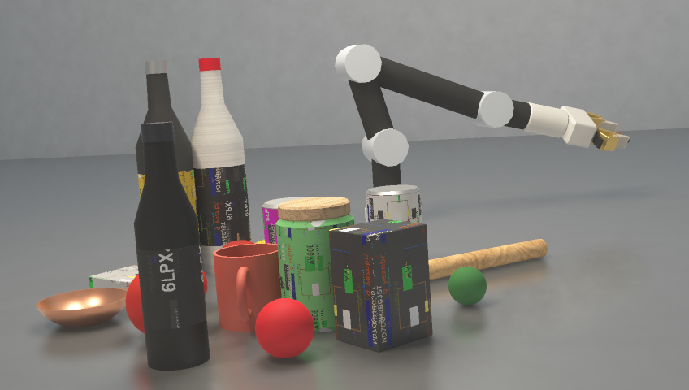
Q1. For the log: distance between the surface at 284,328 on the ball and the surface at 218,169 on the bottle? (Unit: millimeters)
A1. 457 mm

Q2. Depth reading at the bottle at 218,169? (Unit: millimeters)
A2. 1236 mm

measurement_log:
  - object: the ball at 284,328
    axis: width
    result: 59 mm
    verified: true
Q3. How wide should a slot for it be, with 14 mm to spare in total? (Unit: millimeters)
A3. 73 mm

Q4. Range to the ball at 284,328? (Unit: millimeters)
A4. 888 mm

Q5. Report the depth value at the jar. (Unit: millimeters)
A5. 986 mm

